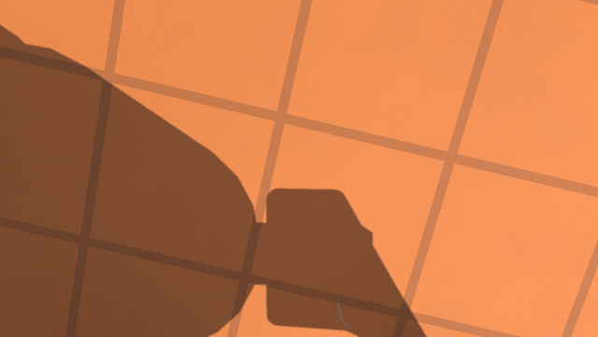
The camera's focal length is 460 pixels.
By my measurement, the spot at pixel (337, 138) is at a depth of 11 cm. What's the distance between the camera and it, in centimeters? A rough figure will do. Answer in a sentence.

You said it's 11 cm.

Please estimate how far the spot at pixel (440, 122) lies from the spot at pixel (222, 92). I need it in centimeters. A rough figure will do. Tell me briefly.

5 cm

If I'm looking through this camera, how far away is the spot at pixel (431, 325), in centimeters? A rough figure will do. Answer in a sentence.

The depth is 12 cm.

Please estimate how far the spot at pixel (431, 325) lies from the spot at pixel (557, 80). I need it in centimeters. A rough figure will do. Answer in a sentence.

I get 7 cm.

